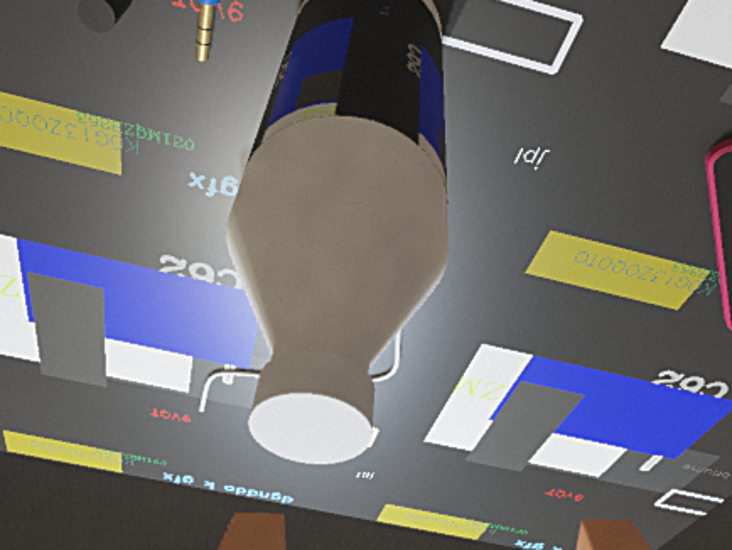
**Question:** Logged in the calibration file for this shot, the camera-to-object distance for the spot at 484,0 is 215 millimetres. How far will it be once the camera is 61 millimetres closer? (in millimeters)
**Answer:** 154

